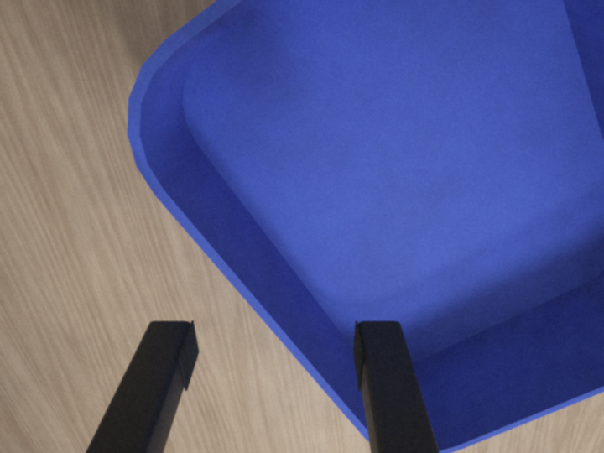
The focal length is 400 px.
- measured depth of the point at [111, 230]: 0.229 m.
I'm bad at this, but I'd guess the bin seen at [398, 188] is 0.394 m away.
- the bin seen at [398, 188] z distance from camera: 0.221 m.
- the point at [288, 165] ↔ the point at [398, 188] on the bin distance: 0.062 m.
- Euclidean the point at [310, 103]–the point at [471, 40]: 0.081 m.
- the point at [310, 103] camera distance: 0.199 m.
